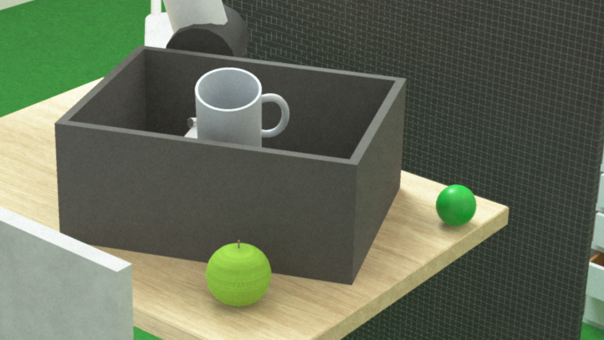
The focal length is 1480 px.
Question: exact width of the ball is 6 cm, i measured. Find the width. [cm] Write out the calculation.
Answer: True size = 6.0 cm (as stated)
Answer: 6.0 cm
